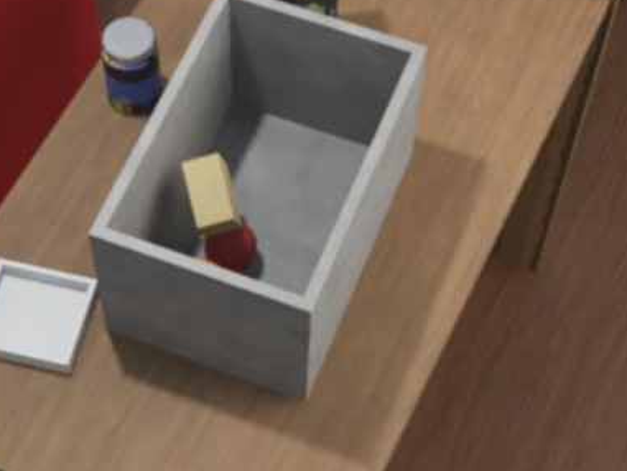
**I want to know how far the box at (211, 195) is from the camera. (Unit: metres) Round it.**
1.8

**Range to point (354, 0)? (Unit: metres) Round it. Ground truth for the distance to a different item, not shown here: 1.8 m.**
2.2

